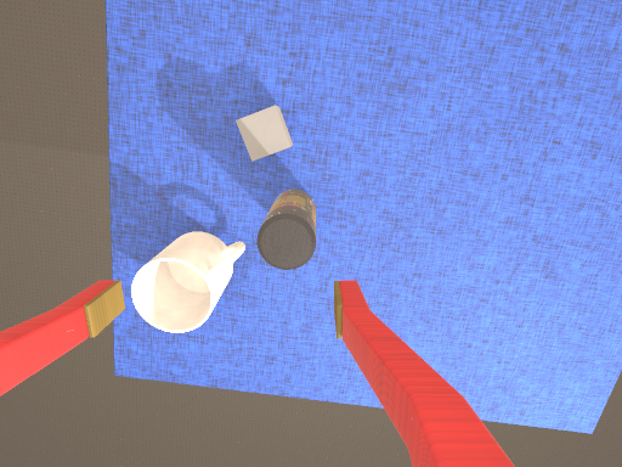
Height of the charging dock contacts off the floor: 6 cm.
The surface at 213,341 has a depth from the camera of 50 cm.
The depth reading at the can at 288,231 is 31 cm.
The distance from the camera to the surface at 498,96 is 40 cm.
